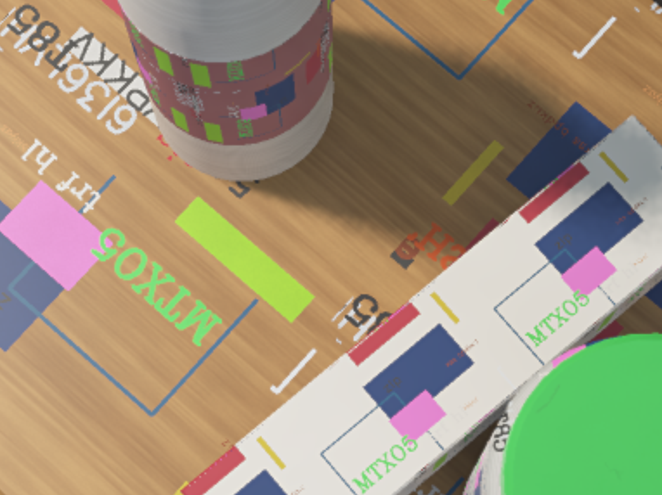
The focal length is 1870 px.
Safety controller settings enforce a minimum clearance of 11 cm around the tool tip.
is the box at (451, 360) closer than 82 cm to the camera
yes
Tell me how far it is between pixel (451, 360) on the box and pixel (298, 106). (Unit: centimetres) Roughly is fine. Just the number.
9
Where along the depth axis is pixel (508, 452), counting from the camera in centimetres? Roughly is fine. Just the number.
45
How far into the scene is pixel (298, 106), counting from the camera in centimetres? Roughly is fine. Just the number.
56
